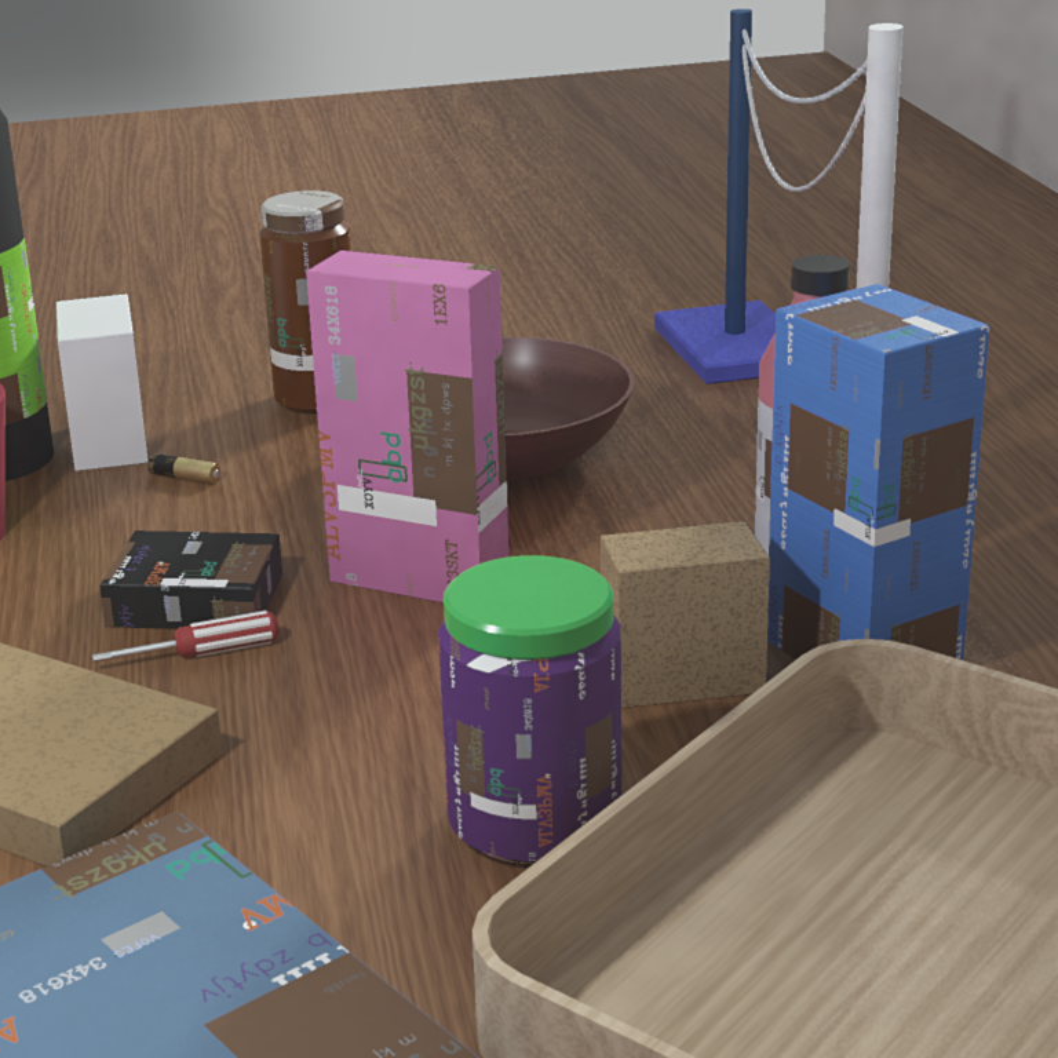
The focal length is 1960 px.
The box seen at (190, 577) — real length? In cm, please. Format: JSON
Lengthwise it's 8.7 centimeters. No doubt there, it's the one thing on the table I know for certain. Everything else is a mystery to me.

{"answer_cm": 8.7}

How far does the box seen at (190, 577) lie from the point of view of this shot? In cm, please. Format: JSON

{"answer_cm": 95.3}

